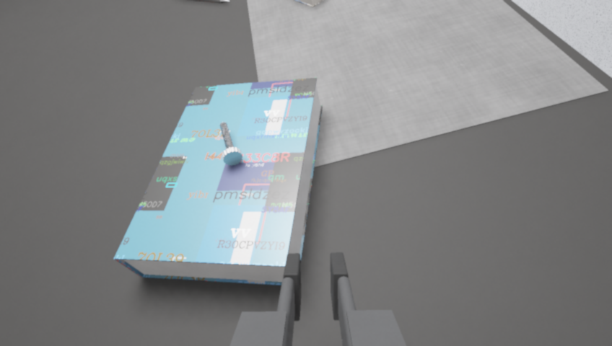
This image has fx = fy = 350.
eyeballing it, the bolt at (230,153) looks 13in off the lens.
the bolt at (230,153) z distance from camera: 9.8in
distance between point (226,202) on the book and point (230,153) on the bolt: 1.4in
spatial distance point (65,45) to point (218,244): 19.3in
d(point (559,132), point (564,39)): 27.1in
